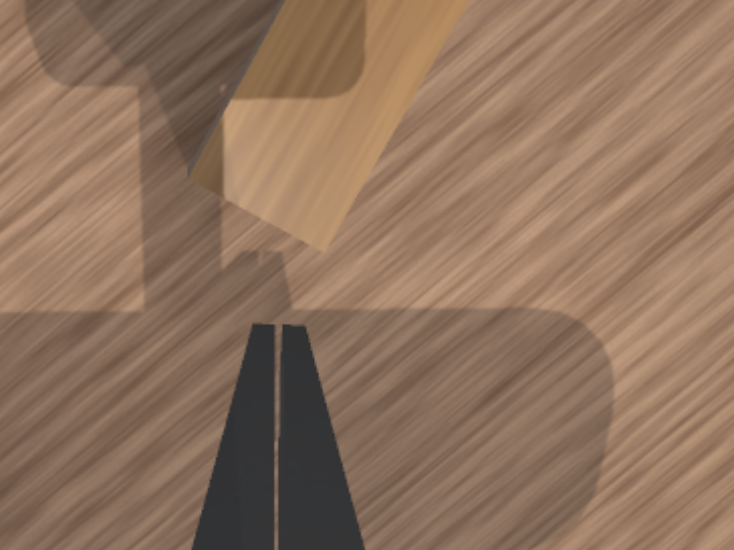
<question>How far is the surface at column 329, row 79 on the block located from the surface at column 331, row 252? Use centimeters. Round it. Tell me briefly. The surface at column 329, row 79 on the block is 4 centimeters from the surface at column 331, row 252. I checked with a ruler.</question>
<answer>Based on your figure, 4 centimeters.</answer>
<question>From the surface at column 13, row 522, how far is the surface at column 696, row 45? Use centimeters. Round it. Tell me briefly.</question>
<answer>Straight line: 17 centimeters.</answer>
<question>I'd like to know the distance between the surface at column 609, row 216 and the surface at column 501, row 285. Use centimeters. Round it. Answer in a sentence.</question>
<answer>It comes to 3 centimeters.</answer>
